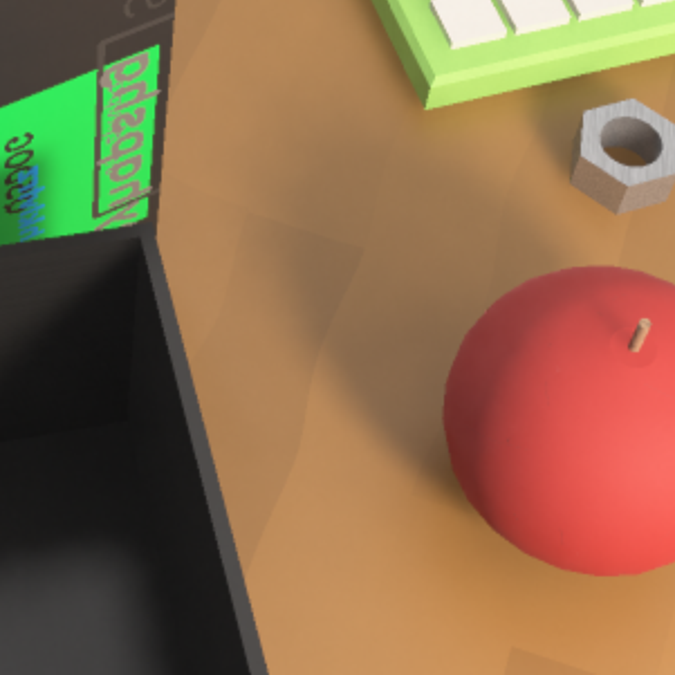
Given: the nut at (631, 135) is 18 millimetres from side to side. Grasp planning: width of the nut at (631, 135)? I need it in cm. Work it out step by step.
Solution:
Real size ~ 1.8 cm (your figure)
So the width is 1.8 cm.
